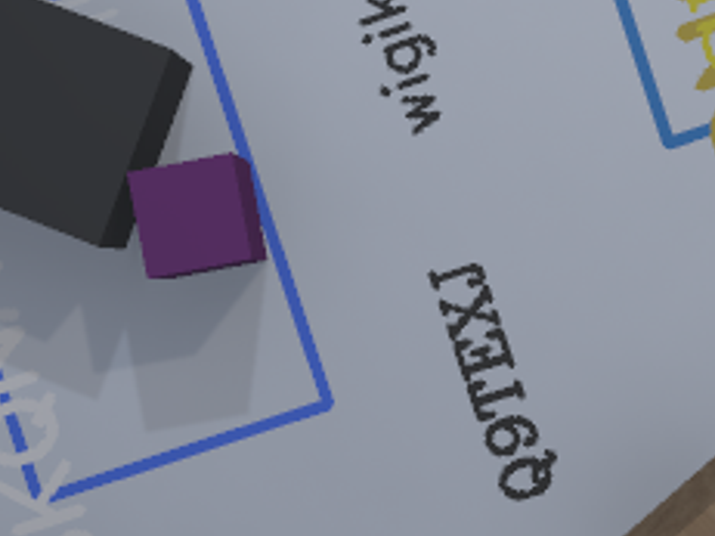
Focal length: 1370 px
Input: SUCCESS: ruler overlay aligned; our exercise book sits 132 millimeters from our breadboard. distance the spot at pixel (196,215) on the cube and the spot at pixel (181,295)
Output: ~33 millimeters.
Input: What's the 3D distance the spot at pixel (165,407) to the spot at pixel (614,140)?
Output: ~131 millimeters.
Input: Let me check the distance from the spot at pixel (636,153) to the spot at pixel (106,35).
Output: ~131 millimeters.
